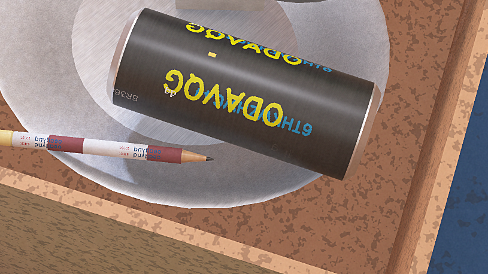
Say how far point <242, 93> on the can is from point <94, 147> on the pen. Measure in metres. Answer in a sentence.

I'd say 0.08 m.

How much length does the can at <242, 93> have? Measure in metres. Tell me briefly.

0.133 m or so.

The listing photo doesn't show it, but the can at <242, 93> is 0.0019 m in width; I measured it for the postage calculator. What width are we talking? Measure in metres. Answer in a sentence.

I think there's been a mix-up: it looks like 0.052 m, not 0.0019 m.

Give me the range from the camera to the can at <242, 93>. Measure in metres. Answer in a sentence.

I'd say 0.664 m.

